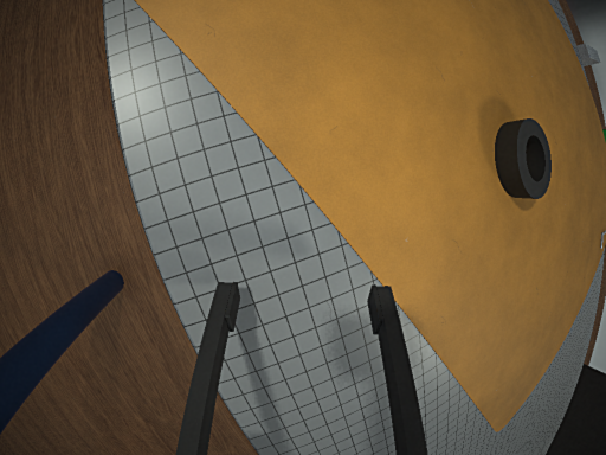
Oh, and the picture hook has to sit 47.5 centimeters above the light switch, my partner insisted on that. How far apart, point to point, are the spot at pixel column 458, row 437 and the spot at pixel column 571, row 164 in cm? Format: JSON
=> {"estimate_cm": 29.4}
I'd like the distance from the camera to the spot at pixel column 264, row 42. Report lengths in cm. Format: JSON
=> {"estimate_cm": 11.1}
